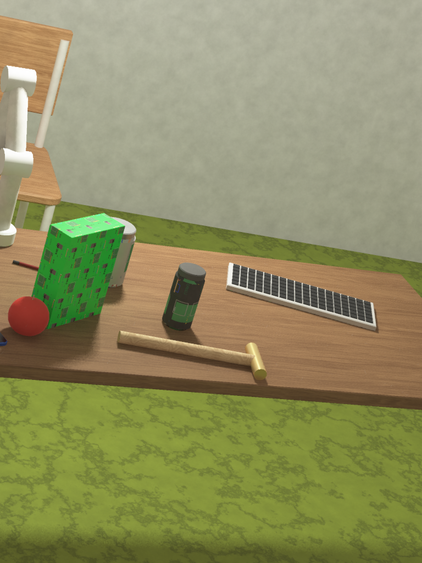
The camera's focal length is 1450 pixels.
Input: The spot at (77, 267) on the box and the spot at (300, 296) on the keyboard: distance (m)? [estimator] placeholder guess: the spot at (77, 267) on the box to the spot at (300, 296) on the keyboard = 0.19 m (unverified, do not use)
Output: 0.67
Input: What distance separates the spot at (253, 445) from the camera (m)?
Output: 4.27
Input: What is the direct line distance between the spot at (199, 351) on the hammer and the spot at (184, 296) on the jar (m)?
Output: 0.13
